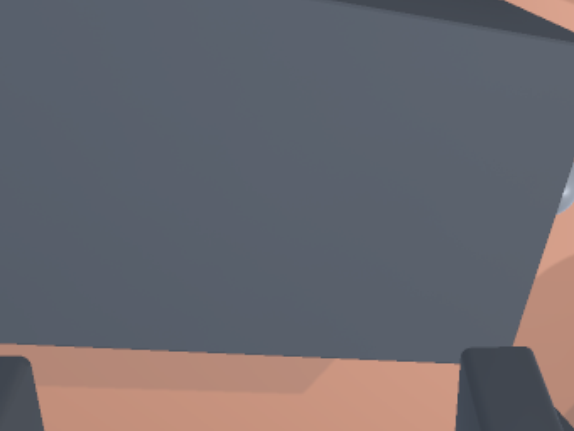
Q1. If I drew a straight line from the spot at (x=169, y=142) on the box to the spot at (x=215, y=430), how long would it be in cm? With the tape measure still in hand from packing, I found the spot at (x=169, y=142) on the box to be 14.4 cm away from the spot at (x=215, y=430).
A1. Between the spot at (x=169, y=142) on the box and the spot at (x=215, y=430), the distance is 14.4 cm.

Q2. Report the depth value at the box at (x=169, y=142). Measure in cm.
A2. Measured from the camera, the box at (x=169, y=142) is 18.3 cm away.

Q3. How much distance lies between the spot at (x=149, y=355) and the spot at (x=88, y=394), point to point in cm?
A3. Measured in 3D, the distance from the spot at (x=149, y=355) to the spot at (x=88, y=394) is 2.3 cm.

